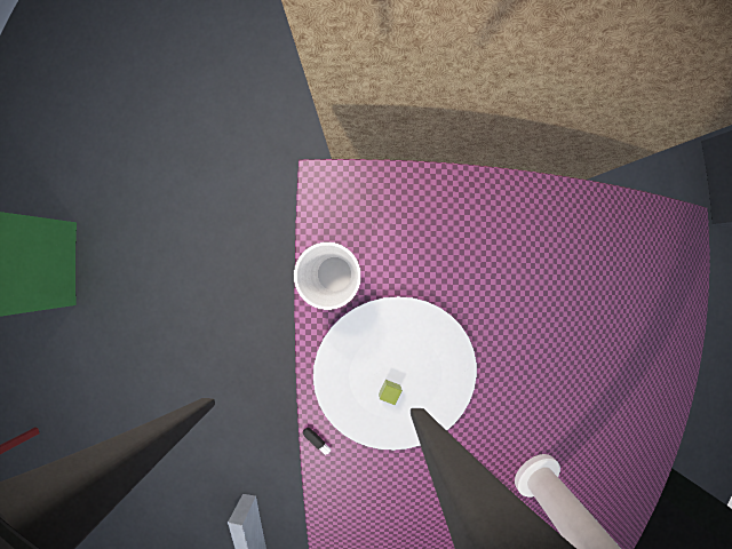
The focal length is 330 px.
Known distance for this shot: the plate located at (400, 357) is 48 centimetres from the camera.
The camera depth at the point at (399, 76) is 52.2 centimetres.
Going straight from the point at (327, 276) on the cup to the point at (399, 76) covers 38.1 centimetres.
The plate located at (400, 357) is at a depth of 48 centimetres.
